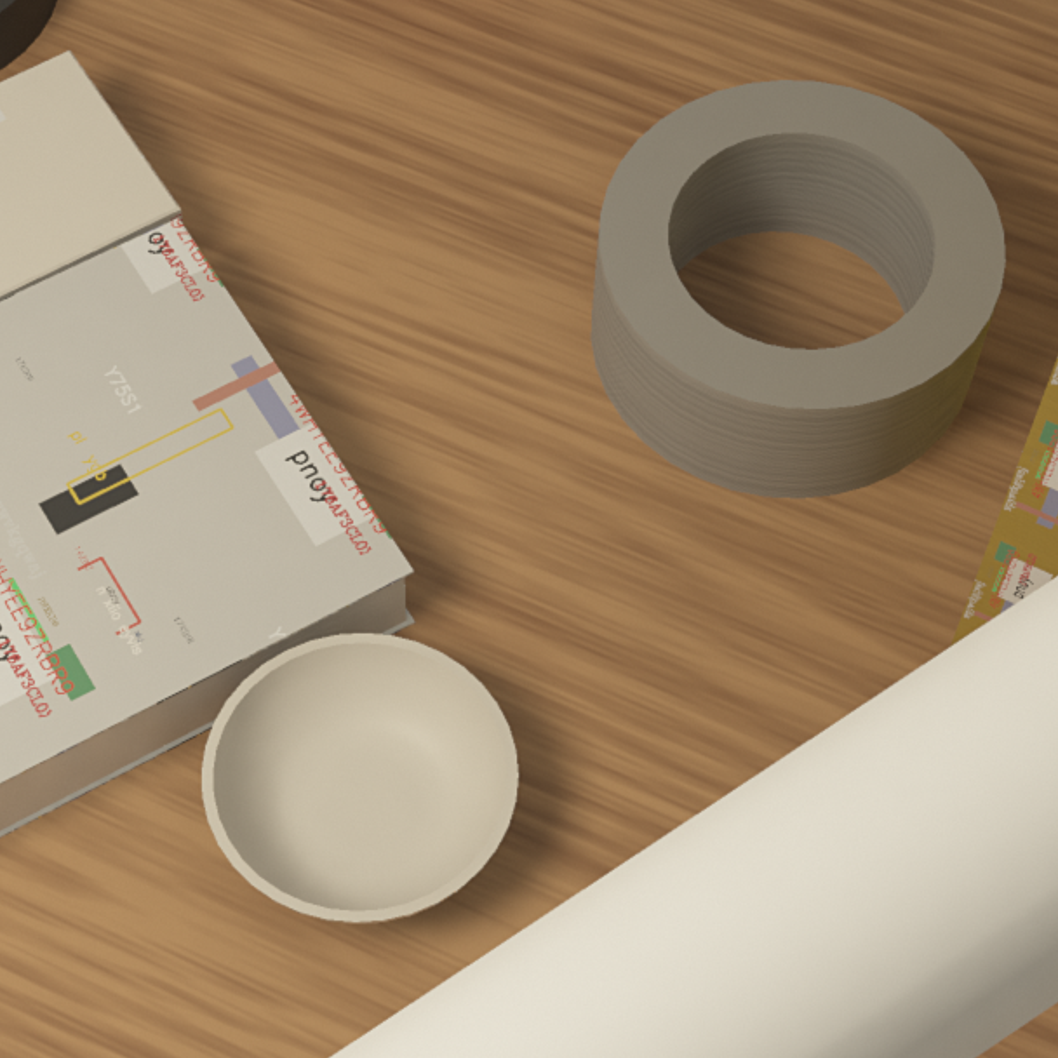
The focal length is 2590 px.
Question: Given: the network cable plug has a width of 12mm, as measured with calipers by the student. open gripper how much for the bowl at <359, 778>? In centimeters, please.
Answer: Around 8.3 centimetres across.

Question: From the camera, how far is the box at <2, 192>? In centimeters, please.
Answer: It's roughly 77.6 centimetres from the lens.

